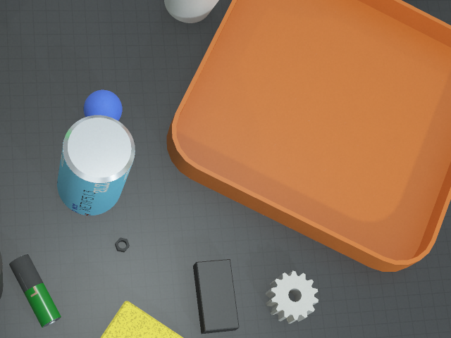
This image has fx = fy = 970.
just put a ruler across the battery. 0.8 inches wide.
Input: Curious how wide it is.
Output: 0.8 inches
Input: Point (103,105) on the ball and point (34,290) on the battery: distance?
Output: 8 inches
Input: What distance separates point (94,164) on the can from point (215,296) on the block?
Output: 7.8 inches
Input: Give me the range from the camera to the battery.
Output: 37.5 inches
